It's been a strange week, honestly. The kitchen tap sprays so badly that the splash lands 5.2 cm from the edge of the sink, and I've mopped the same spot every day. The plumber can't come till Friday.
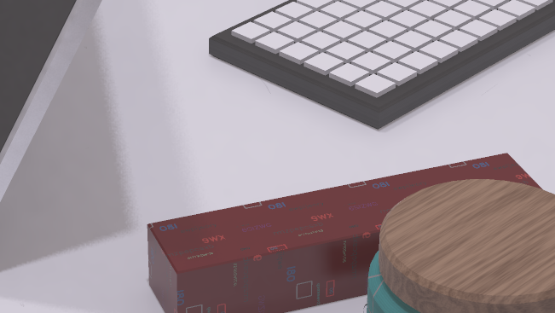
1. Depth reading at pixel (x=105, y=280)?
About 85.8 cm.
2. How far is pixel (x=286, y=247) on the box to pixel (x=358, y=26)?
About 27.1 cm.
